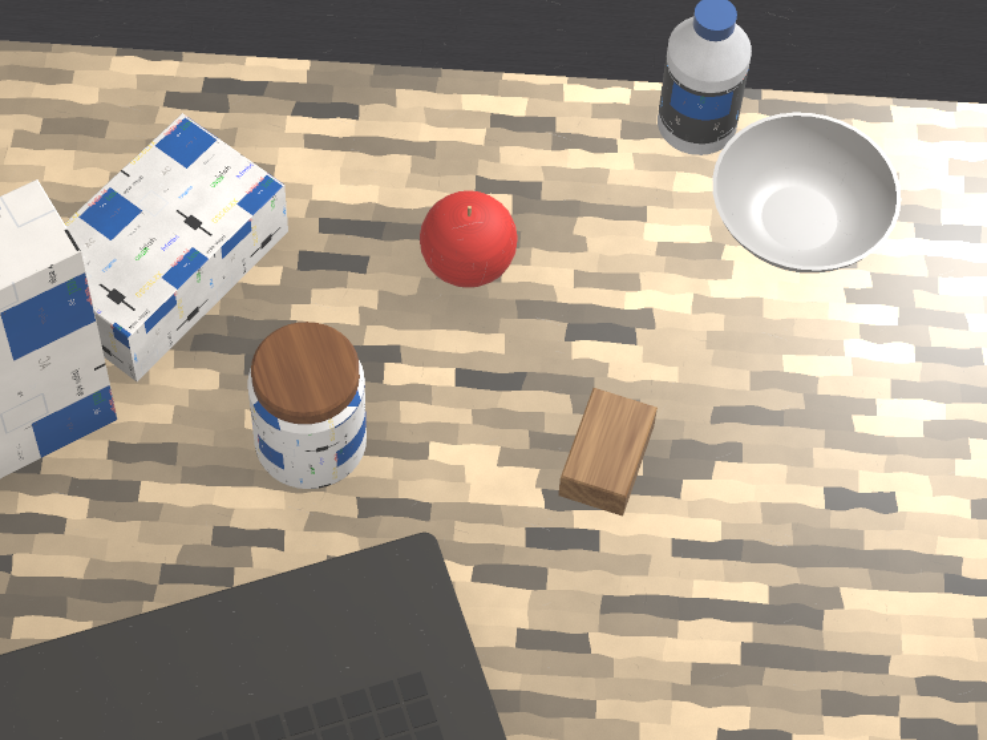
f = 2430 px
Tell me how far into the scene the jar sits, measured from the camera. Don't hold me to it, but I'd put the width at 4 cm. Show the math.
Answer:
Real span ≈ 7.5 cm
Edge pixels: (250, 407), (364, 403)
Apparent span = √((364 - 250)² + (407 - 403)²) = 114 px
Depth = focal length · real span / apparent span = 2430 · 7.5 / 114 = 159.9 cm
